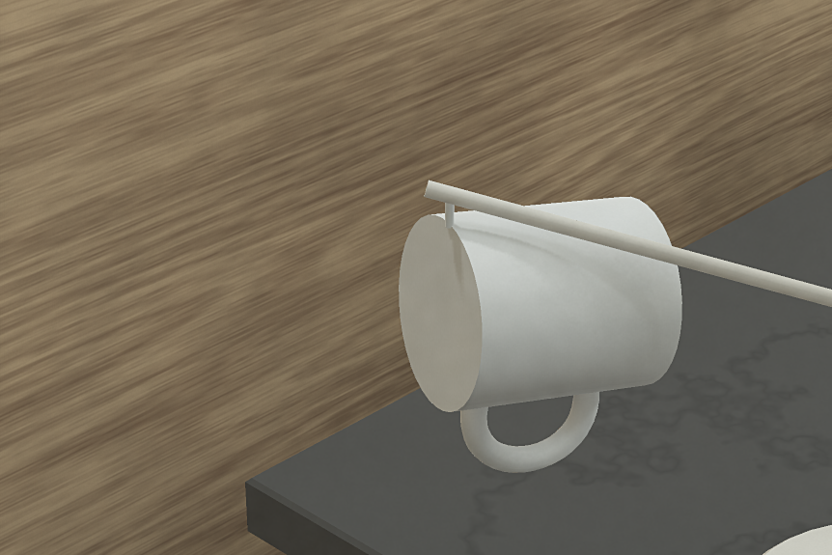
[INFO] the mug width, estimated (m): 0.094
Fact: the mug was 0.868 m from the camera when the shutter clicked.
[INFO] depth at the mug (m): 0.868
